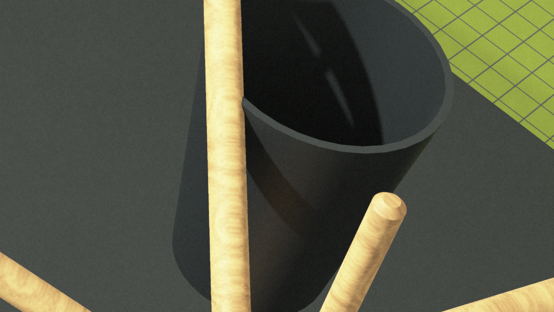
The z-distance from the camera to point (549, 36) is 2408 mm.
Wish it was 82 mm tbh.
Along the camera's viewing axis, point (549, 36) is 2408 mm out.
